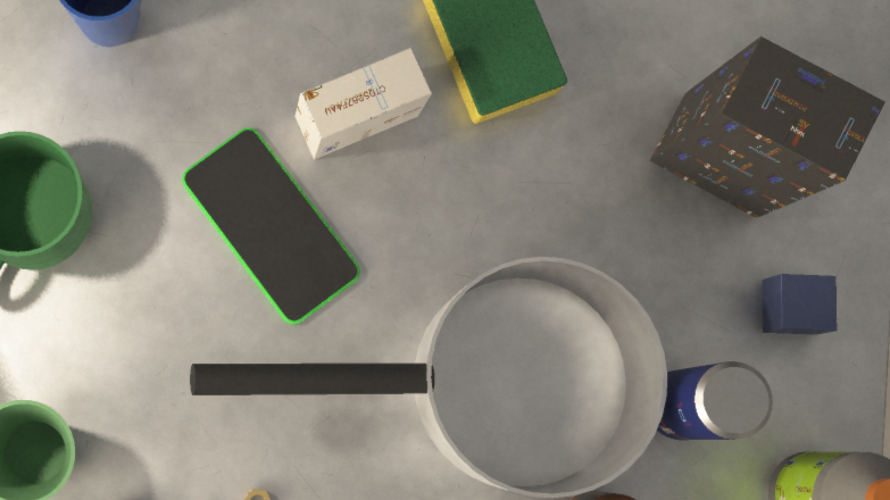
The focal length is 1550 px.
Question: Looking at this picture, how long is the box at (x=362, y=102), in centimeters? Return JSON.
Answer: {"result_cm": 10}

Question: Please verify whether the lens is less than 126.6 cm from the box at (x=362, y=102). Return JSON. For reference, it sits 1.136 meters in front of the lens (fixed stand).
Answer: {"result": true}

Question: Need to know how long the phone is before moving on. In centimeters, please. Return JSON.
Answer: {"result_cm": 14.8}

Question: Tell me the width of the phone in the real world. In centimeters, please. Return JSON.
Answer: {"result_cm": 7}

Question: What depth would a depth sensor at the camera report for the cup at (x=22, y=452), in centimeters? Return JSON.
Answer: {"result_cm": 117.9}

